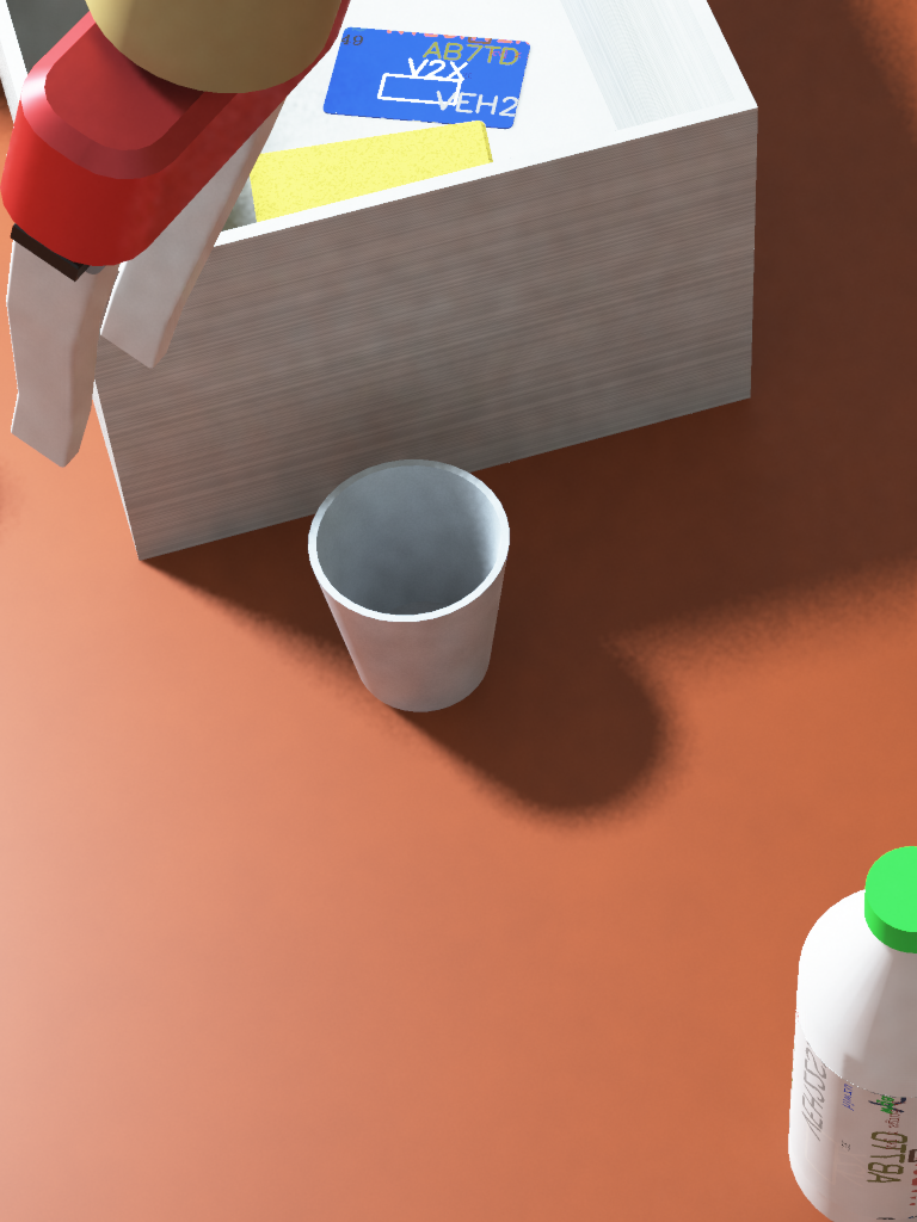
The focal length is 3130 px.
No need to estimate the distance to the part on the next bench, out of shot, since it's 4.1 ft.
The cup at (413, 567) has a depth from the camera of 4 ft.
